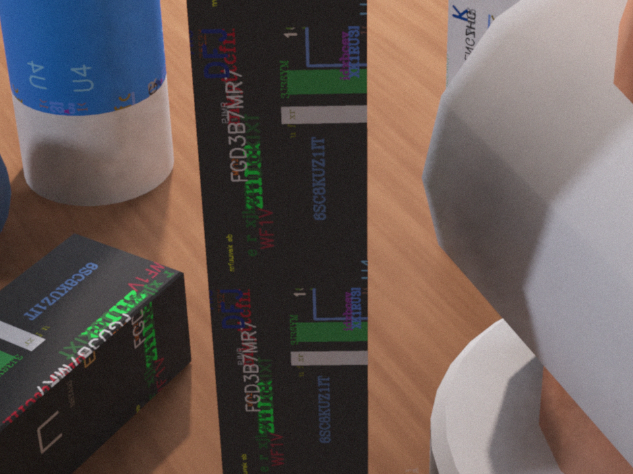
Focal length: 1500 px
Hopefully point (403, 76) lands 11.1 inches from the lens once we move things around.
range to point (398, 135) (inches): 24.2
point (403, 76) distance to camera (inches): 25.8
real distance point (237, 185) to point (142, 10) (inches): 8.7
